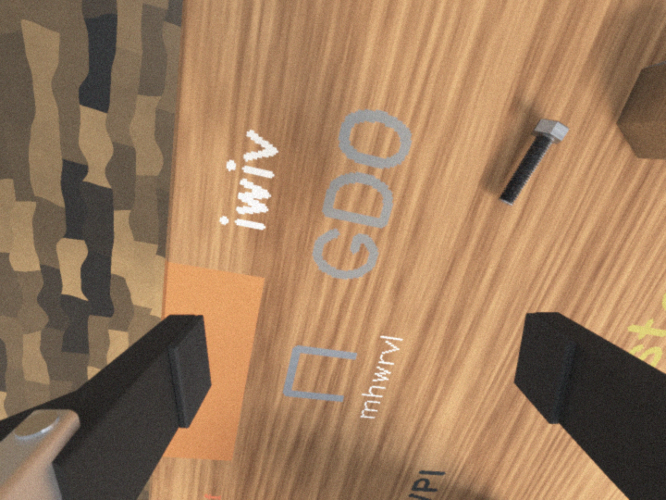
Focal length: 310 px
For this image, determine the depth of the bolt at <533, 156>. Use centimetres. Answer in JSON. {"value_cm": 10.9}
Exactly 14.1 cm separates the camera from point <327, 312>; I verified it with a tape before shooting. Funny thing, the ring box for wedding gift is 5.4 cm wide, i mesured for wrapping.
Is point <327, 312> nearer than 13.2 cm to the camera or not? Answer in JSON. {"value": false}
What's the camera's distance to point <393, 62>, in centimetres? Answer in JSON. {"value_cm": 11}
